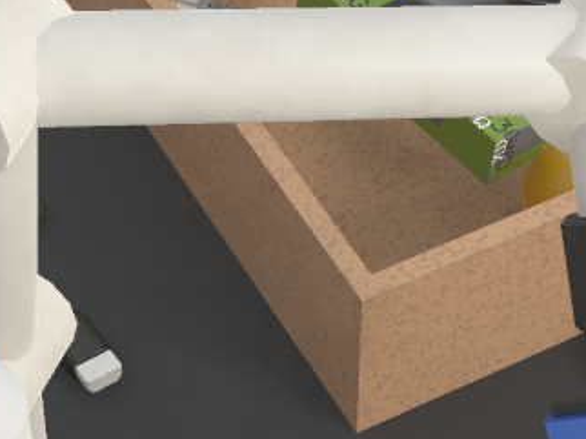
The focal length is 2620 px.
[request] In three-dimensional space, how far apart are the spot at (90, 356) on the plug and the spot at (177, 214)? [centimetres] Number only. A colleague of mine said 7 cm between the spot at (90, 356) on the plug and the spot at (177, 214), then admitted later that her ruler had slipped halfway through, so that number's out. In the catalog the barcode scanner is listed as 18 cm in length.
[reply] 13.3
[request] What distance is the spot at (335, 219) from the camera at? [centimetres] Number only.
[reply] 160.1
